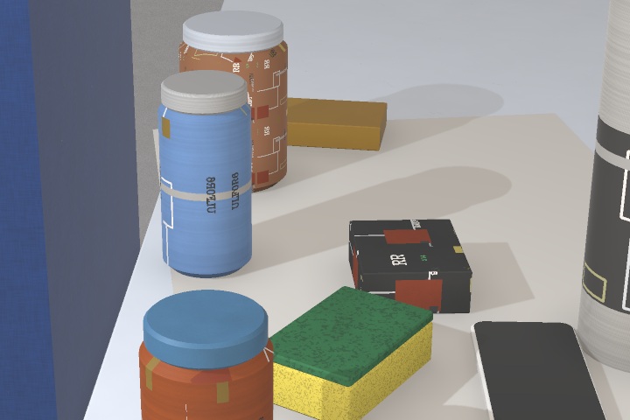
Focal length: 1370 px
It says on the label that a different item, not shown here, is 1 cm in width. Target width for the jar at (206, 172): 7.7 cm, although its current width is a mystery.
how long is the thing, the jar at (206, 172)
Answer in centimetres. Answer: It comes to about 14.8 cm.
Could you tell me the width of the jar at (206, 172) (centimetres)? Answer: About 6.4 cm.
